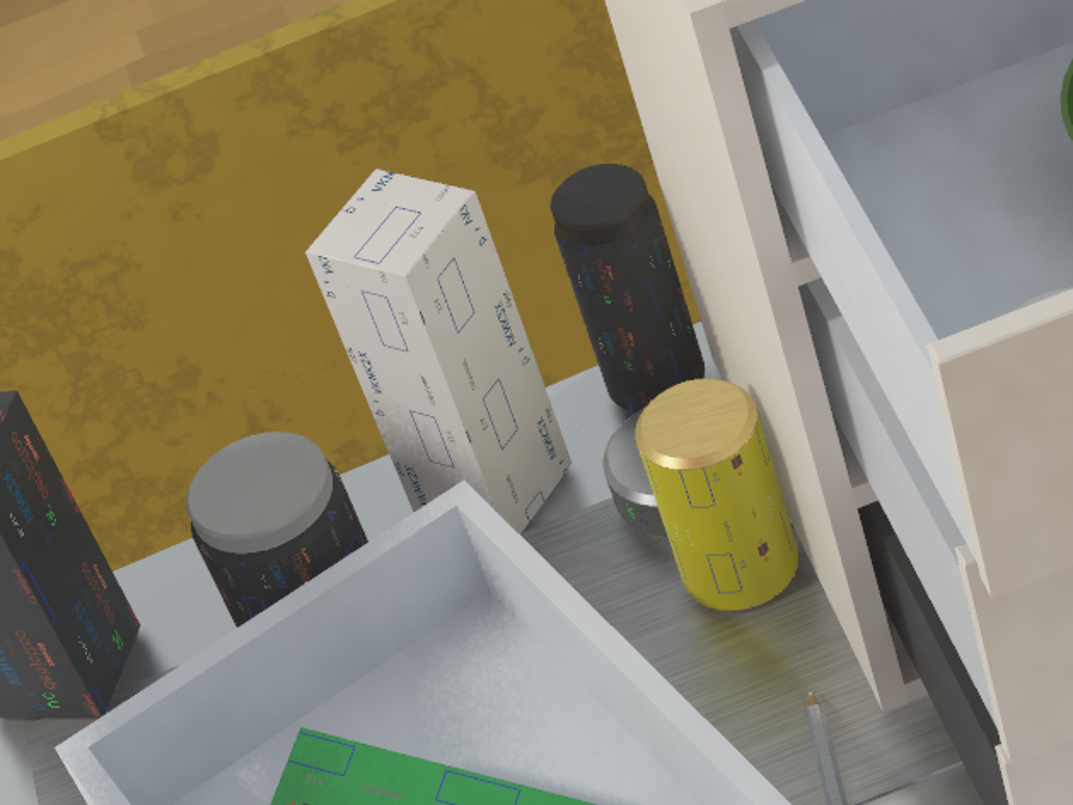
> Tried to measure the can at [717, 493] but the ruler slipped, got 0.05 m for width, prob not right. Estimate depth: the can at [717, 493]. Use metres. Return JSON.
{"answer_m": 1.58}
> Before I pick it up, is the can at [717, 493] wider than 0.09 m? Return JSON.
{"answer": false}
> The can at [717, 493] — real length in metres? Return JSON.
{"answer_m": 0.13}
